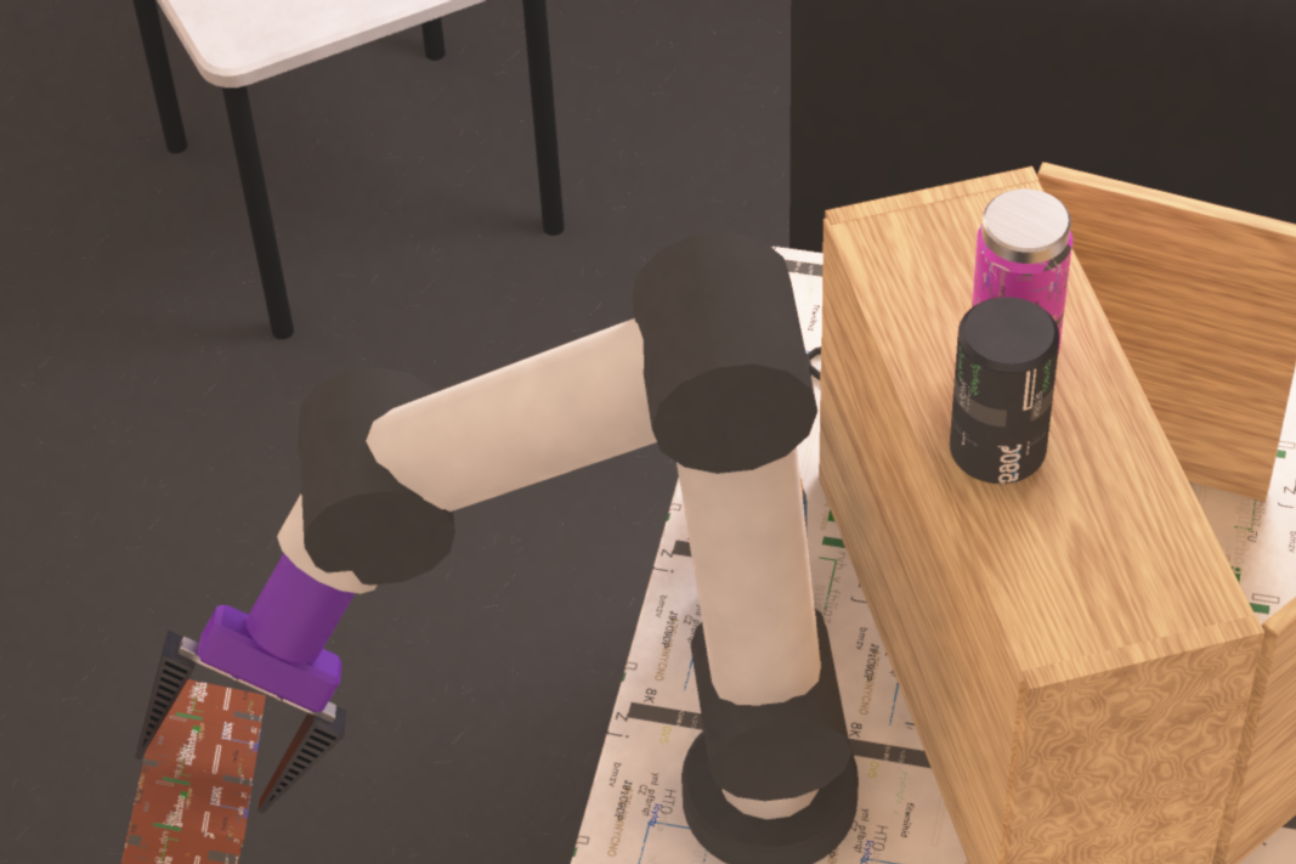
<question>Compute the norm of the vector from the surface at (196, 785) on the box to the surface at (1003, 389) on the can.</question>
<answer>About 0.62 m.</answer>
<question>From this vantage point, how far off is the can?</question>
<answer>About 1.83 m.</answer>
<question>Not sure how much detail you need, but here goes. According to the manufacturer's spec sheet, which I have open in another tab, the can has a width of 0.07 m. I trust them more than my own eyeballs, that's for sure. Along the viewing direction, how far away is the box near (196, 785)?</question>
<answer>About 2.1 m.</answer>
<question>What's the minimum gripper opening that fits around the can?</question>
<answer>0.07 m.</answer>
